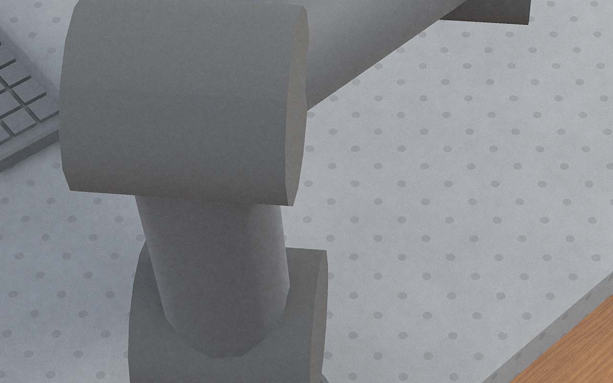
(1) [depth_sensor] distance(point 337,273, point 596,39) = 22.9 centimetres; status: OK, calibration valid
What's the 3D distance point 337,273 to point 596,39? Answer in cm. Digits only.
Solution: 22.9
